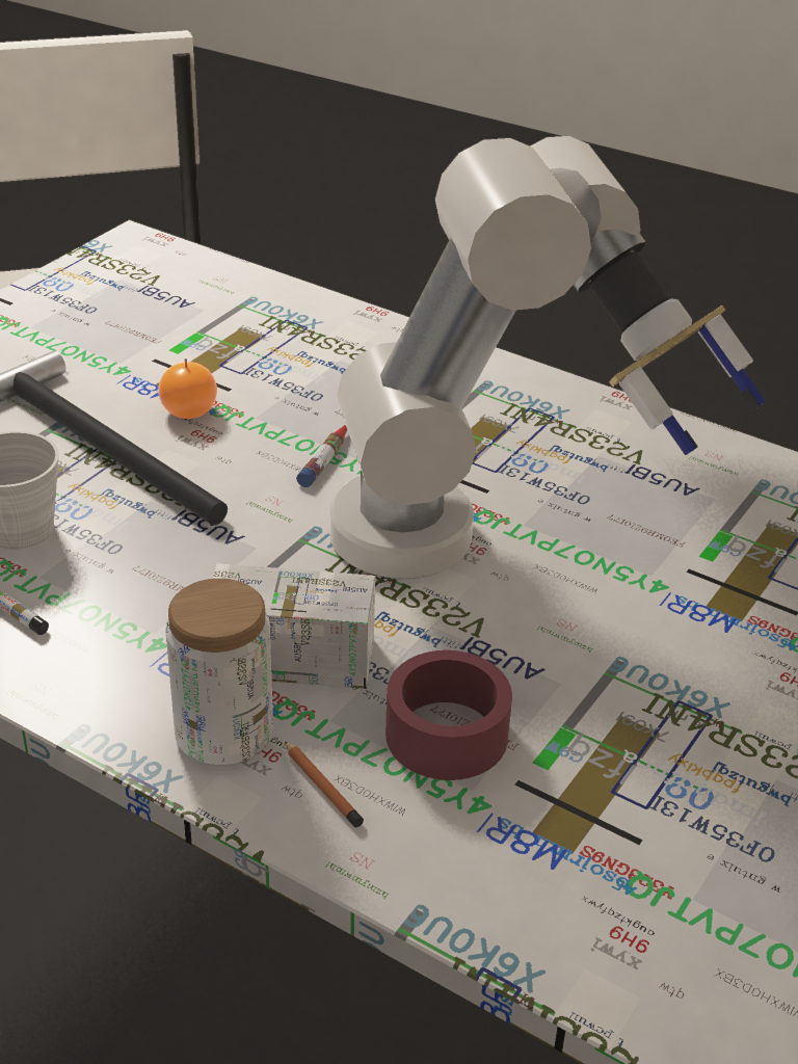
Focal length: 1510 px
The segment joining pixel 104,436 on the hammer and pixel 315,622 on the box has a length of 40.2 cm.
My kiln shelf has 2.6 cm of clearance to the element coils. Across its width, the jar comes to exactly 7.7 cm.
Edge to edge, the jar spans 7.7 cm.
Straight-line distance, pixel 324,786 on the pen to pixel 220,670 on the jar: 12.8 cm.
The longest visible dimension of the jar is 14.9 cm.
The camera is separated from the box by 123.5 cm.
